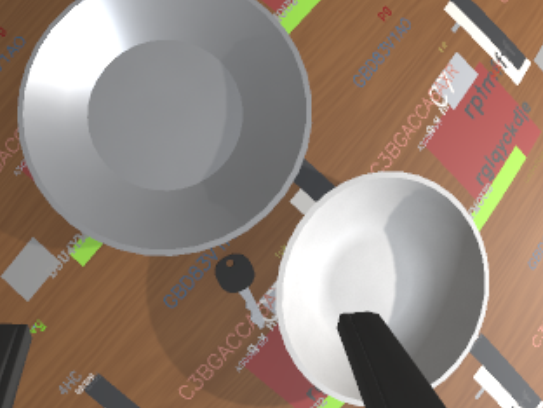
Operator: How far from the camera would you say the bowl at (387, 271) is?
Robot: roughly 10.6 inches
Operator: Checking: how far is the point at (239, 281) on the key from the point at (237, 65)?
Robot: roughly 4.5 inches
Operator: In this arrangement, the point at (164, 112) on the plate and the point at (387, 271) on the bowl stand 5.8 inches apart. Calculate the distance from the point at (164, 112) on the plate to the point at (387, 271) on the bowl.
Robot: 5.8 inches
